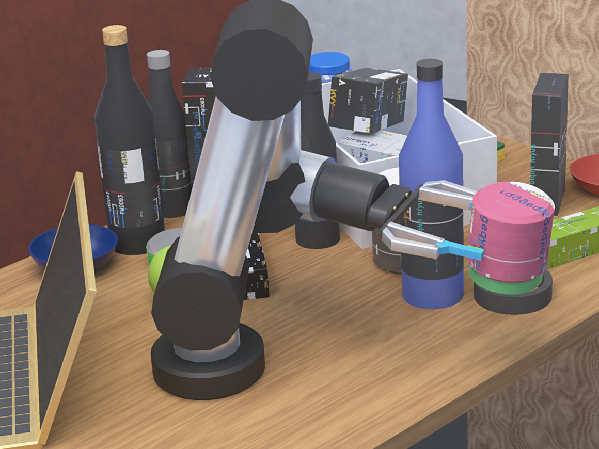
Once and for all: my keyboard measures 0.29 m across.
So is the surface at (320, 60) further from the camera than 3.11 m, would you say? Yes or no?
no
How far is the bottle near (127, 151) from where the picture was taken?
1.89 m
